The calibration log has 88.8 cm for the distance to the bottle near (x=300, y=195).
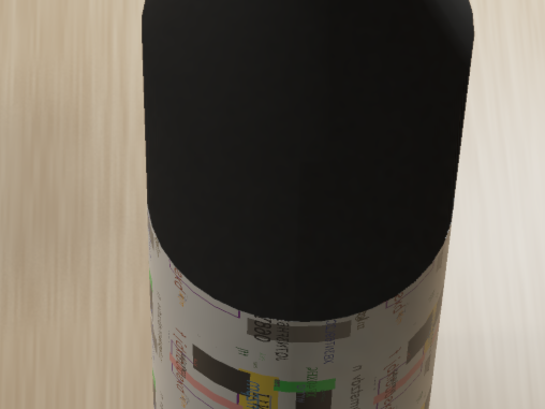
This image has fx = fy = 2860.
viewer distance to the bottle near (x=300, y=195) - 88.8 cm.
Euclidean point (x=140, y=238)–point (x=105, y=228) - 1.5 cm.
